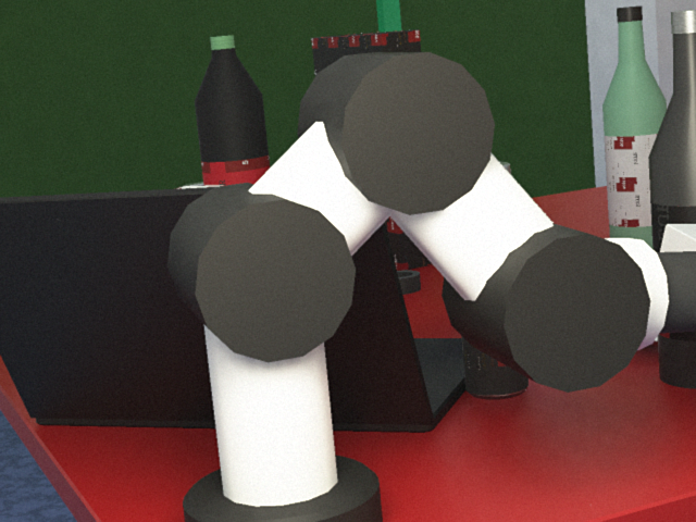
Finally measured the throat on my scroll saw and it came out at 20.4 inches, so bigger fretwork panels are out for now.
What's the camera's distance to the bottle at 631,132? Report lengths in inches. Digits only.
61.4
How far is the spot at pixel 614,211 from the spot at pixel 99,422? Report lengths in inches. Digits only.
29.6
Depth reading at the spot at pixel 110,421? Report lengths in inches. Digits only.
43.5
